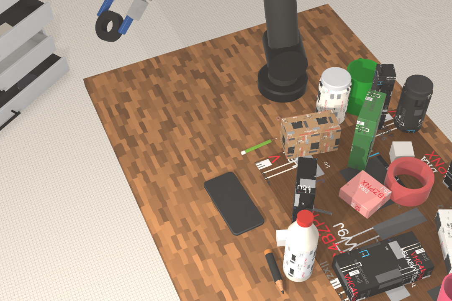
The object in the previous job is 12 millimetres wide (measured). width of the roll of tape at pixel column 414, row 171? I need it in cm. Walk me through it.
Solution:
Distance ≈ 136.4 cm
Edge pixels: (386, 174), (431, 189)
Apparent size = √((431 − 386)² + (189 − 174)²) = 47 px
Focal length ≈ 640 px
Real size = distance × apparent size / focal length = 136.4 × 47 / 640 = 10.0 cm
